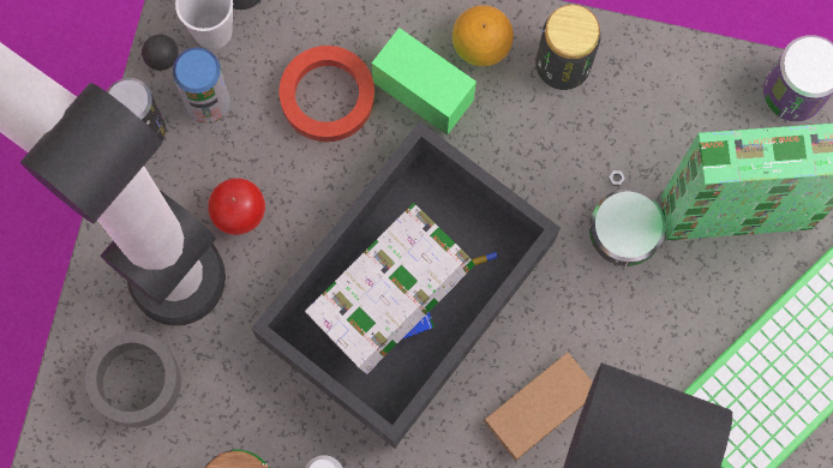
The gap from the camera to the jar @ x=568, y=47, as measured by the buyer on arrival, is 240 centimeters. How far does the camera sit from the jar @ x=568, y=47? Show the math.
Distance from the camera ≈ 240.0 cm, as given
No estimate is needed, so the answer is 240.0 cm.
